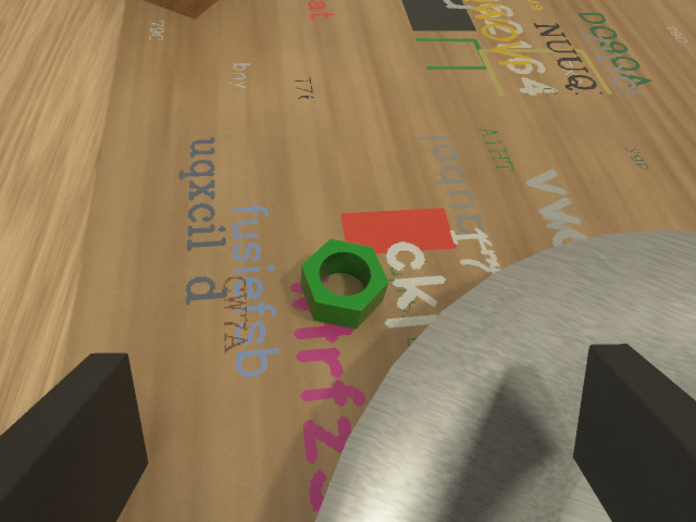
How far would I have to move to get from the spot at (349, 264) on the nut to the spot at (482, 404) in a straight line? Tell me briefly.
That's roughly 4.1cm.
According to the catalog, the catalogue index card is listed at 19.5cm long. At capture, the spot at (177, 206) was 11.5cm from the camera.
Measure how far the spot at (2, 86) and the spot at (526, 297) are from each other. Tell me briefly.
Straight line: 14.4cm.
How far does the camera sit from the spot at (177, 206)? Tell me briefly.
It's 11.5cm away.
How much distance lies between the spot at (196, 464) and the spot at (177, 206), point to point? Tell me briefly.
Straight line: 5.8cm.
